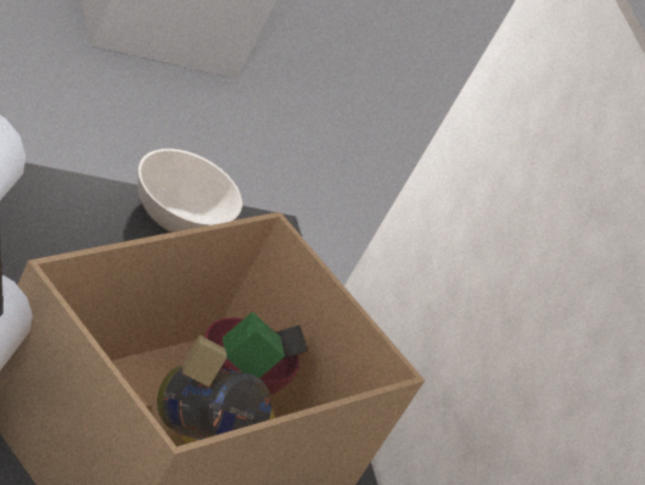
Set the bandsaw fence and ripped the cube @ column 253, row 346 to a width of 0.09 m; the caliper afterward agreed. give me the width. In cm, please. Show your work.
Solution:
Actual size: about 9.0 cm, as given
So the width is 9.0 cm.
